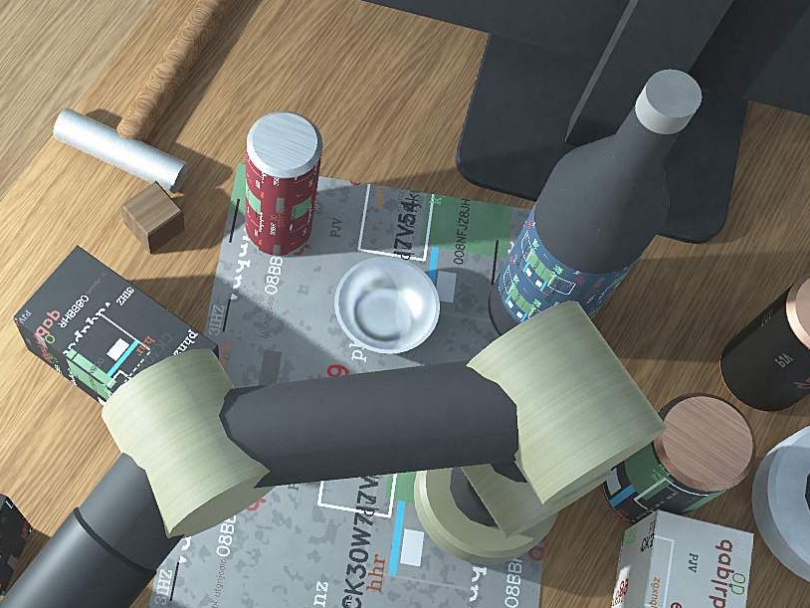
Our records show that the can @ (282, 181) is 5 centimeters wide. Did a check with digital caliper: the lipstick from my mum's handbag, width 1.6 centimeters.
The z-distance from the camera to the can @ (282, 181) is 80 centimeters.
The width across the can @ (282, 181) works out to 5 centimeters.
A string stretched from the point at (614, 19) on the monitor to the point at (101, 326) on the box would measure 43 centimeters.
